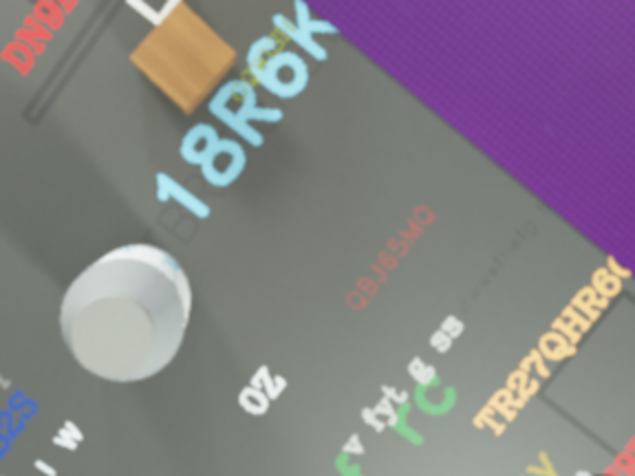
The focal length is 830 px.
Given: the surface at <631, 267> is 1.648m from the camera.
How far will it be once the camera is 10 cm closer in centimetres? 154.8
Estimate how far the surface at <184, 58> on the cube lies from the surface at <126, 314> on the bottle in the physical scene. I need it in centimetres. 16.5
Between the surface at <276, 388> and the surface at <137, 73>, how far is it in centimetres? 21.5
